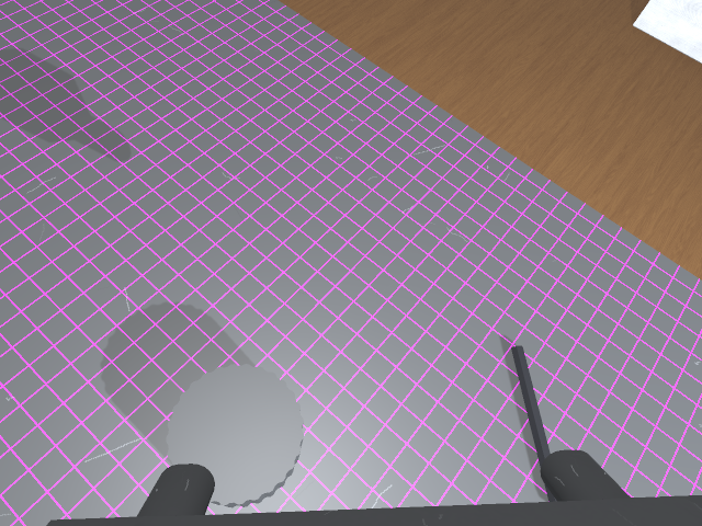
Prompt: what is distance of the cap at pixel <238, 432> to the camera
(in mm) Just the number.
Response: 202

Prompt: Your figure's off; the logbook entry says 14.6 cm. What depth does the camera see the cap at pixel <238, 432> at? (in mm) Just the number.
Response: 146

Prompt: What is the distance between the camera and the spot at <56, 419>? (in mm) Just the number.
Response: 161

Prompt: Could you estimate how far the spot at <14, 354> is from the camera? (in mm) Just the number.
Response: 169

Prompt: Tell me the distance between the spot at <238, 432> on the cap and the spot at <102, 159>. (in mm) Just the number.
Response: 139

